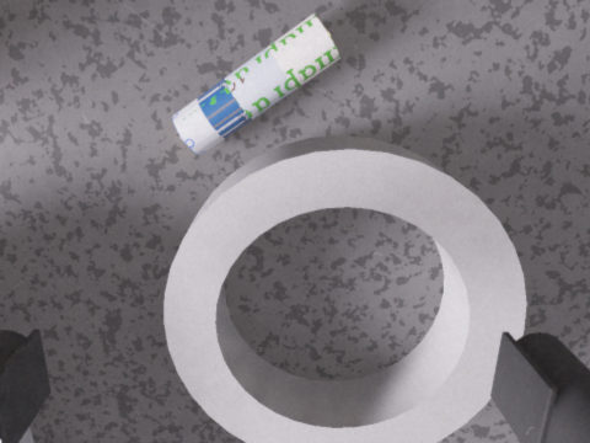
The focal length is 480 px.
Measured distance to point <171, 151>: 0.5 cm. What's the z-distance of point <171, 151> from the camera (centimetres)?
That 0.5 cm doesn't fit this picture. I'd estimate 15.2 cm.

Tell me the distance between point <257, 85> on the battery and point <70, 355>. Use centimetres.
About 12.4 cm.

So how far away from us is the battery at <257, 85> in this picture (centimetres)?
About 13.2 cm.

